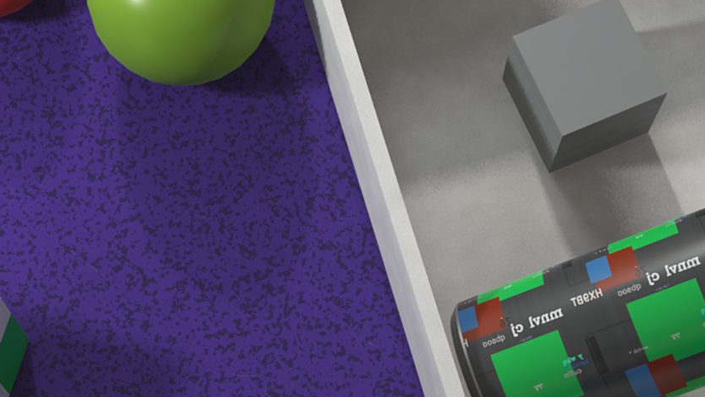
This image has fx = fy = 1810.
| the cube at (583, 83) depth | 76.2 centimetres |
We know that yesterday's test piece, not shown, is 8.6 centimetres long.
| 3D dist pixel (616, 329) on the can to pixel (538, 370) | 3.4 centimetres |
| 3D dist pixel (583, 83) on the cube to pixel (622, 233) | 7.4 centimetres |
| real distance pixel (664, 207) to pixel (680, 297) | 11 centimetres |
